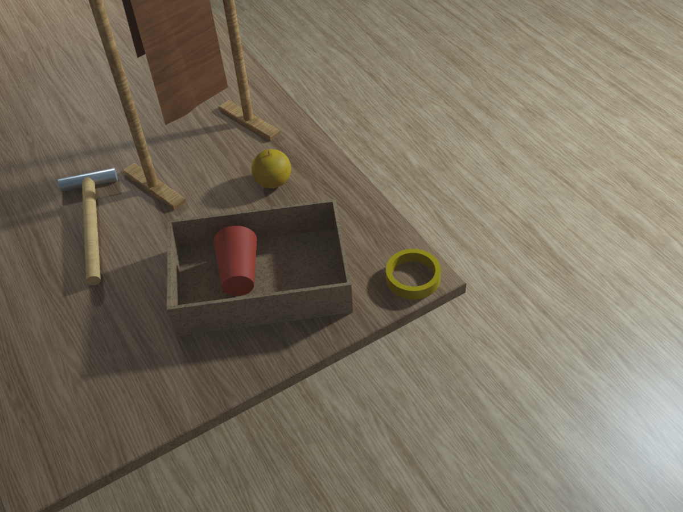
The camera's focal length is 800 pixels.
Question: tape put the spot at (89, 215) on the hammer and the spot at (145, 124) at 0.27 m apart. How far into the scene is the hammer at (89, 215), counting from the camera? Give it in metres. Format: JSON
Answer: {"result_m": 1.37}

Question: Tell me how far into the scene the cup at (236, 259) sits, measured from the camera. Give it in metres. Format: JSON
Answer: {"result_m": 1.23}

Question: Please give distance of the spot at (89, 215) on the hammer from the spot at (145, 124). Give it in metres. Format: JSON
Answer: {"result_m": 0.27}

